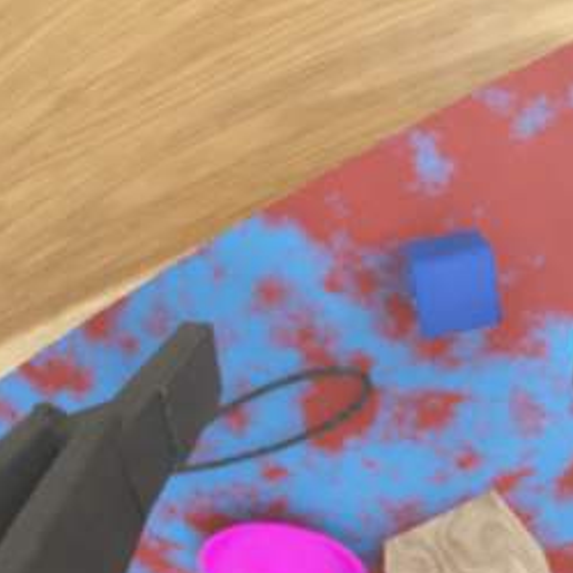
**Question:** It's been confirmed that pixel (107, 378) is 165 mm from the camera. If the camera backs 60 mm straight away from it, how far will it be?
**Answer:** 225 mm

